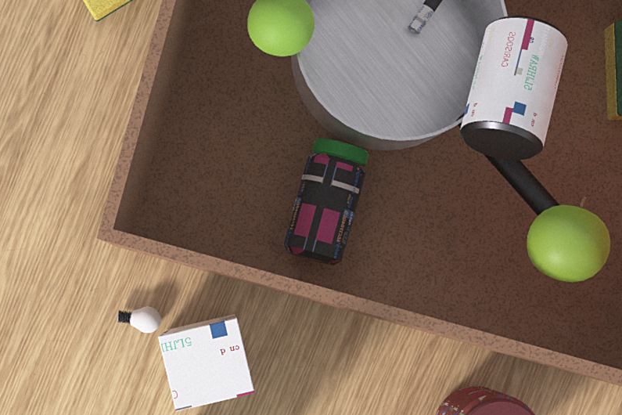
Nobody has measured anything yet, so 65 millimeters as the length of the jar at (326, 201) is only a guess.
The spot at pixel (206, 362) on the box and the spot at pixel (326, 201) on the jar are 227 millimeters apart.
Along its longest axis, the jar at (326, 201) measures 118 millimeters.
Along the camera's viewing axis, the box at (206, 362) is 1158 millimeters out.
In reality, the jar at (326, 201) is 58 millimeters wide.
